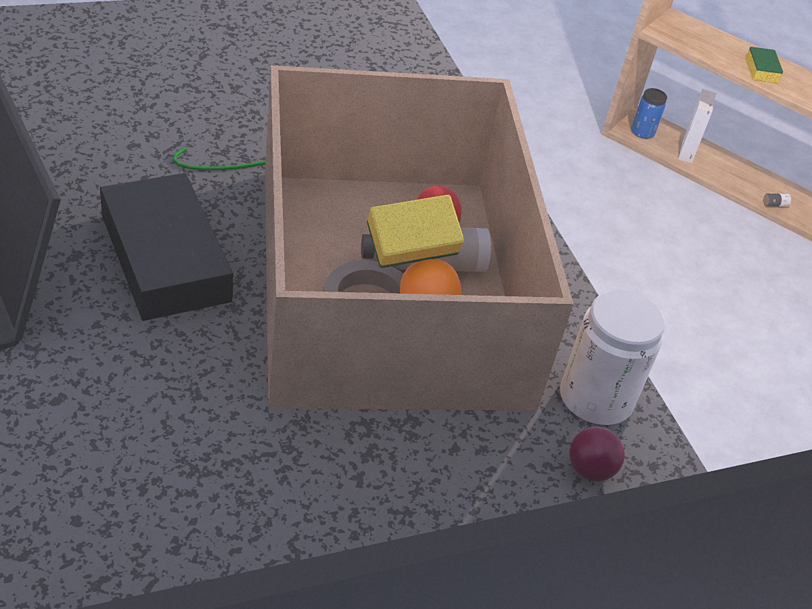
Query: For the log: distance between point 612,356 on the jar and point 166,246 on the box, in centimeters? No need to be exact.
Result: 52
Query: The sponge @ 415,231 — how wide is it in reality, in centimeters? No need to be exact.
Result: 7
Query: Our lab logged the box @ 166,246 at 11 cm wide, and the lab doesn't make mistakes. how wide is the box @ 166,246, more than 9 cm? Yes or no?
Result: Yes
